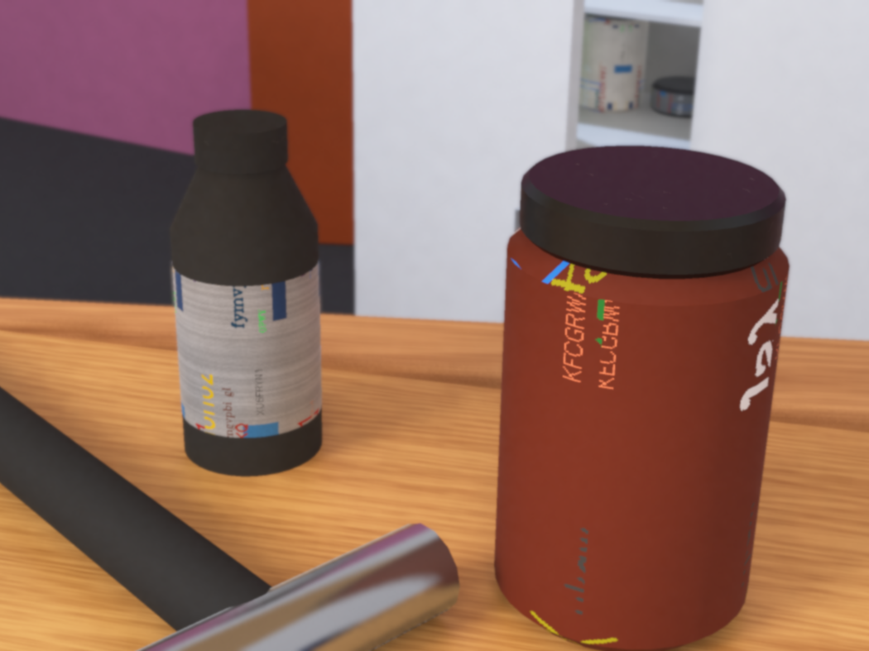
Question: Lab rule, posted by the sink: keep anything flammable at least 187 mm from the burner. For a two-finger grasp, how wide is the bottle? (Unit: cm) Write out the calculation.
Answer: Depth ≈ 44.3 cm
Edges: (174, 294), (318, 290)
Size in pixels = √((318 - 174)² + (294 - 290)²) = 144 px
Focal length ≈ 1350 px
Actual size = depth × size in pixels / focal length = 44.3 × 144 / 1350 = 4.7 cm
